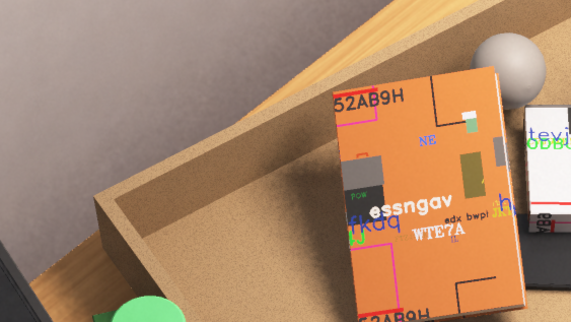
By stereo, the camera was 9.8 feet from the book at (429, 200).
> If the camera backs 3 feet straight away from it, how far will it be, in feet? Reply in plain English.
Going by the figure you gave, it's 12.8 feet.
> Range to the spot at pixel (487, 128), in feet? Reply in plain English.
9.8 feet from the camera.
